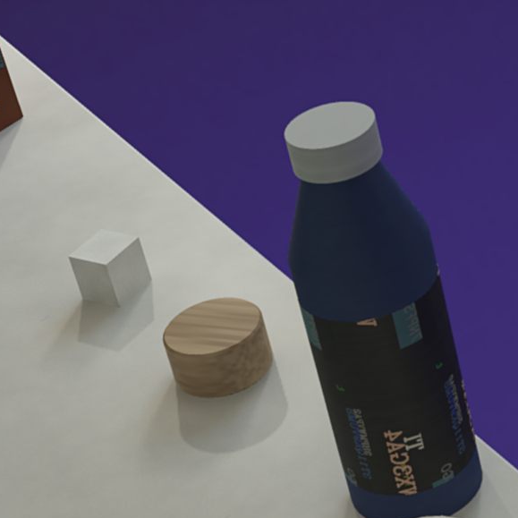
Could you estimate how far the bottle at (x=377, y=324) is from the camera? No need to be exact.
66 cm
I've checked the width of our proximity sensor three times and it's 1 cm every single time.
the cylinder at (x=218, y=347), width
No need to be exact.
4 cm
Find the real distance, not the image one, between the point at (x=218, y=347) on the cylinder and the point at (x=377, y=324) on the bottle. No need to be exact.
14 cm
